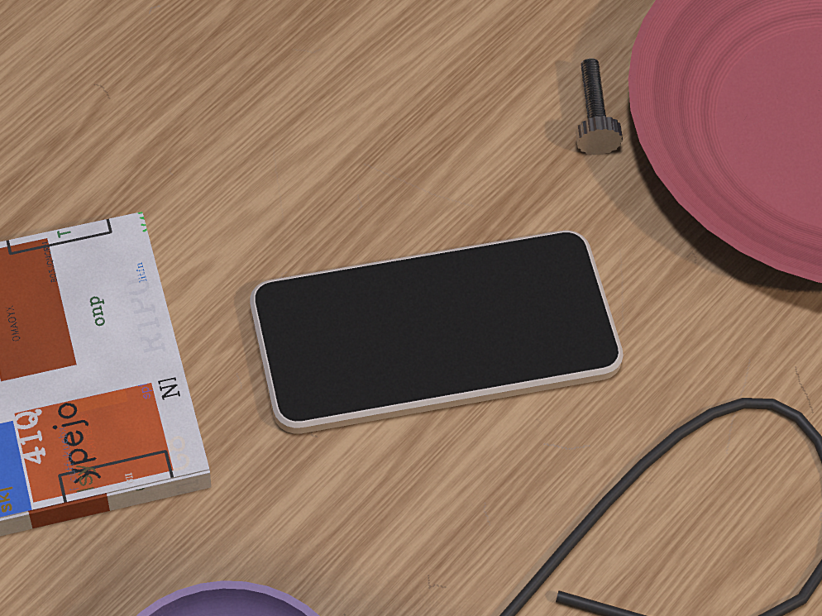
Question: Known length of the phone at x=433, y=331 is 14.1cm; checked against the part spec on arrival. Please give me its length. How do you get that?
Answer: Physical size = 14.1 cm (your figure)
So the length is 14.1 cm.
